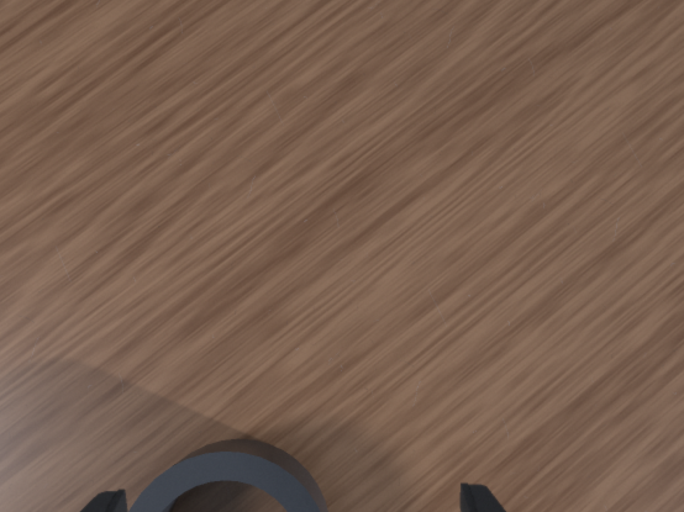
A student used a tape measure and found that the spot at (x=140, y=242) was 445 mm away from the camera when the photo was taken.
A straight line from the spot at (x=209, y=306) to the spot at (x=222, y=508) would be 133 mm long.
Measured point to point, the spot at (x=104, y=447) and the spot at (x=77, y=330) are 80 mm apart.
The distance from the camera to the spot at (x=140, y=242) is 445 mm.
